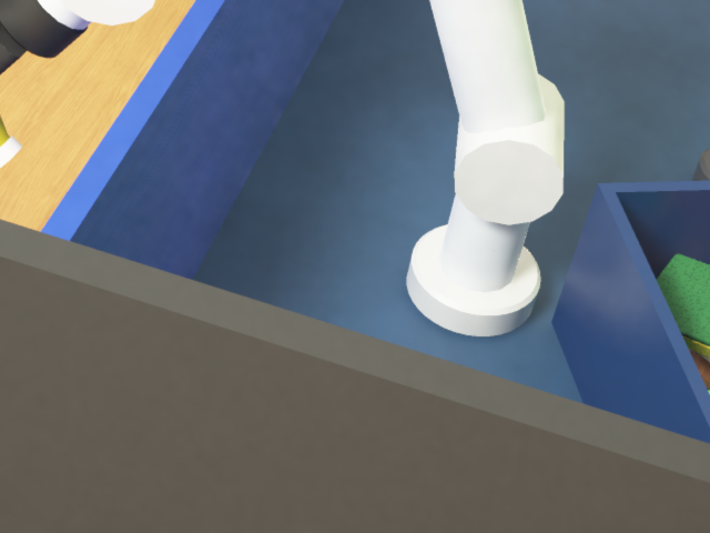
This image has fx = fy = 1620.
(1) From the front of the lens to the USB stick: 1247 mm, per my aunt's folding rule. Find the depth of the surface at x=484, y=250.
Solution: About 1420 mm.
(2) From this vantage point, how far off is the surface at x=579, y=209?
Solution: About 1613 mm.
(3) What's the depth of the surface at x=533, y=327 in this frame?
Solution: About 1483 mm.
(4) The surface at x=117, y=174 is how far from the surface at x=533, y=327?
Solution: About 512 mm.
